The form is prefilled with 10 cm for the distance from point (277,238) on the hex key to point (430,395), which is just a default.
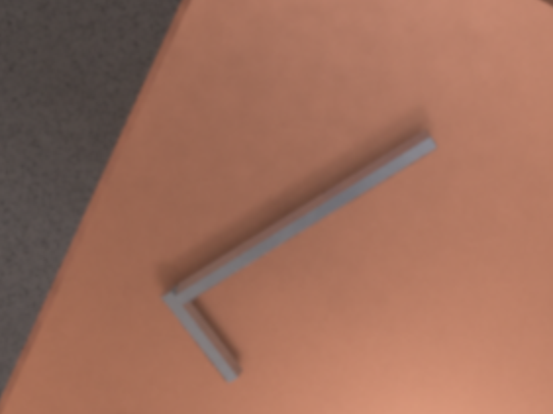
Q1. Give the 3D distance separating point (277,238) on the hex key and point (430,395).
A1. ~6 cm

